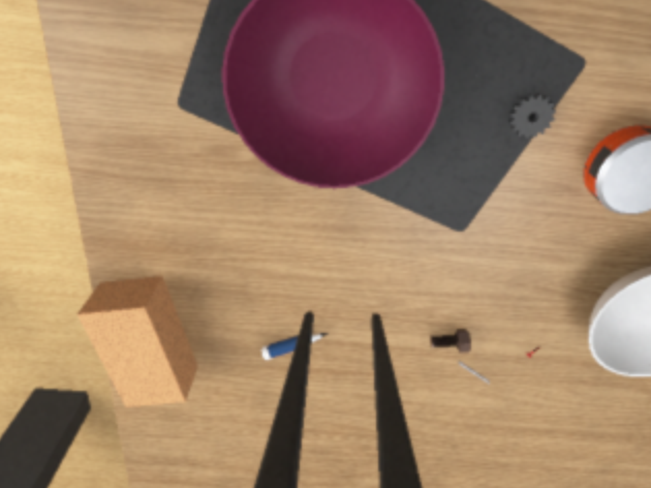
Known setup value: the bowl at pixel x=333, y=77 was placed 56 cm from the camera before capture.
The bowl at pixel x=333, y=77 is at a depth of 56 cm.
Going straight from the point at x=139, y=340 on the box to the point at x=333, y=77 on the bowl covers 48.9 cm.
